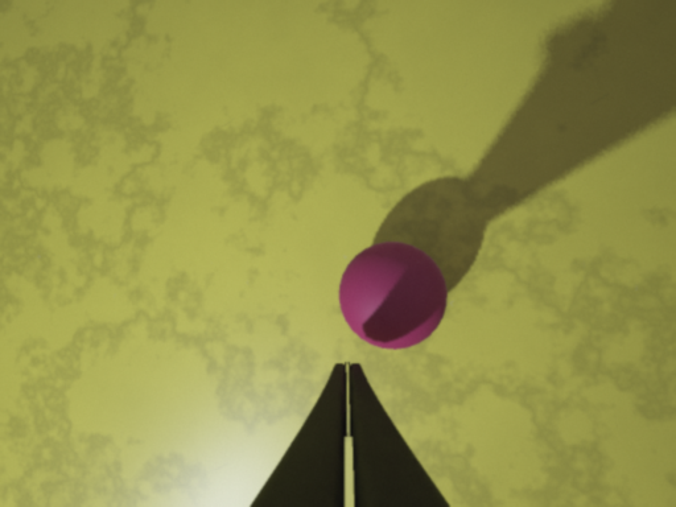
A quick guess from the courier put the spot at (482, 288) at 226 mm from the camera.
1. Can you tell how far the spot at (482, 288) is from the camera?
about 210 mm
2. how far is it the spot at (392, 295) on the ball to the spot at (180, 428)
about 179 mm
